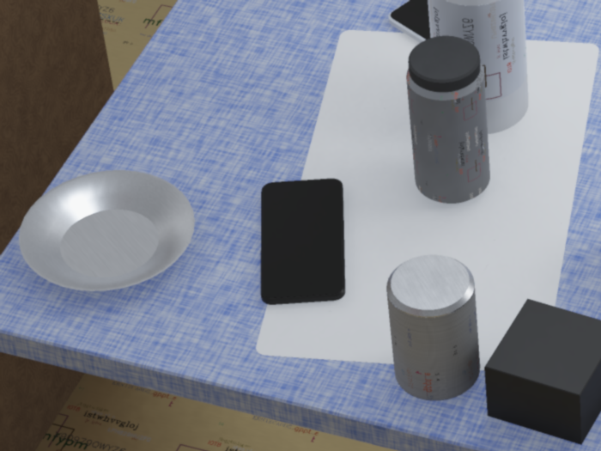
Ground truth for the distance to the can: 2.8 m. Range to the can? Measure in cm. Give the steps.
Distance = 280.0 cm (from the question)
So the depth is 280.0 cm.
